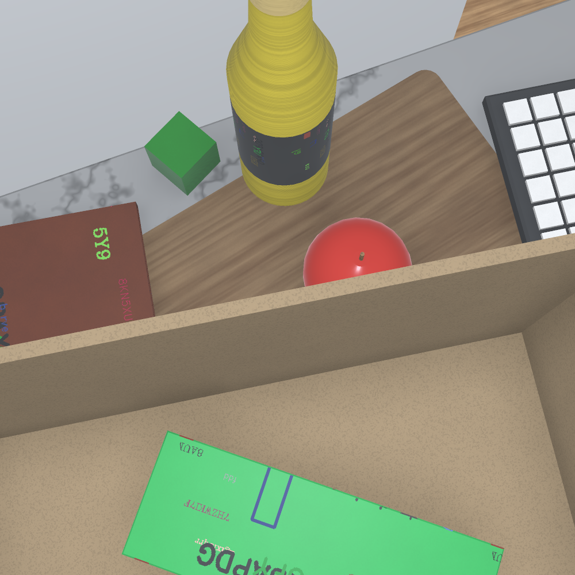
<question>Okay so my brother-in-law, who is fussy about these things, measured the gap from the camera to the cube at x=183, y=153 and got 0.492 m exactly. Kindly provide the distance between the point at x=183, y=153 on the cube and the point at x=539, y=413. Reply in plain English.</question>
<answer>The vector from the point at x=183, y=153 on the cube to the point at x=539, y=413 has a length of 0.247 m.</answer>
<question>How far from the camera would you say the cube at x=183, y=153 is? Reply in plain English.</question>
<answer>The cube at x=183, y=153 has a depth from the camera of 0.492 m.</answer>
